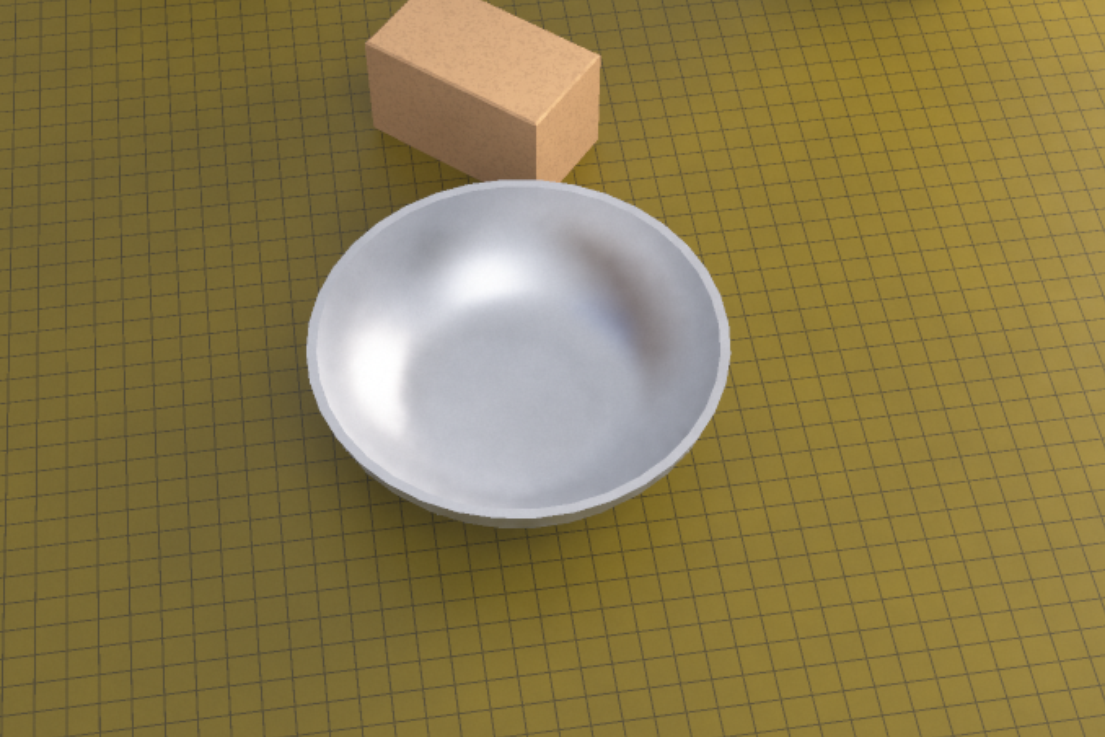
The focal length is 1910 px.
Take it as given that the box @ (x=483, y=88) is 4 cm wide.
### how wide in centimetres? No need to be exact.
4 cm

